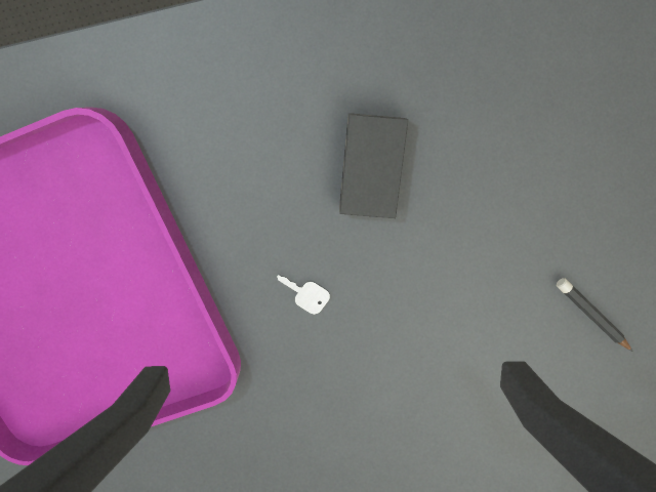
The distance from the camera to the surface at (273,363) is 48.8 cm.
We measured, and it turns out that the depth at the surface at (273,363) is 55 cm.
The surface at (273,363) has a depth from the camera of 55 cm.
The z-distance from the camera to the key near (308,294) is 52.1 cm.
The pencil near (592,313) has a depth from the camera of 52 cm.
